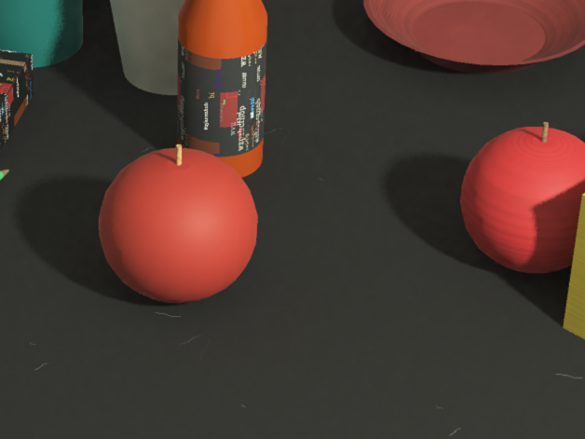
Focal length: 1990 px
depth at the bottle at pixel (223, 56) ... 1.017m
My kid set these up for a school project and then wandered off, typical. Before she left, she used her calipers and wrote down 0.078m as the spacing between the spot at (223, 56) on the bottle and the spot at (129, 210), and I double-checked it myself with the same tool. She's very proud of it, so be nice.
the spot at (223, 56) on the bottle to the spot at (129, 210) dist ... 0.078m
